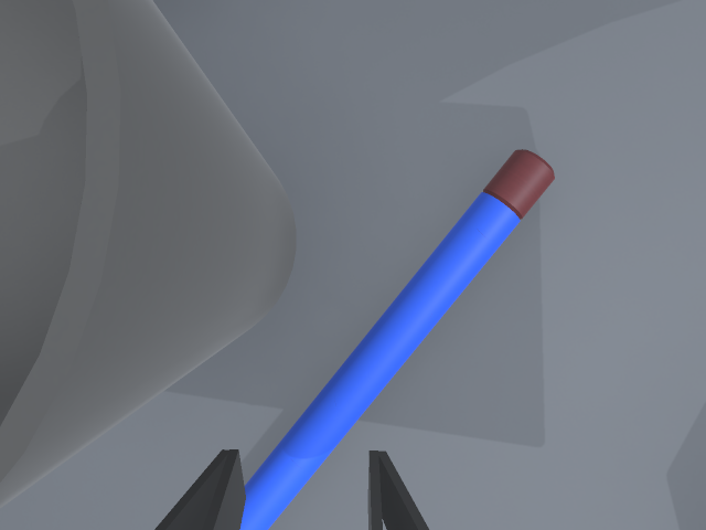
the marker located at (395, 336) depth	125 mm
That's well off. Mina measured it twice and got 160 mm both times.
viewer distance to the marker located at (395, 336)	160 mm
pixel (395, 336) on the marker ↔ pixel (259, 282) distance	52 mm
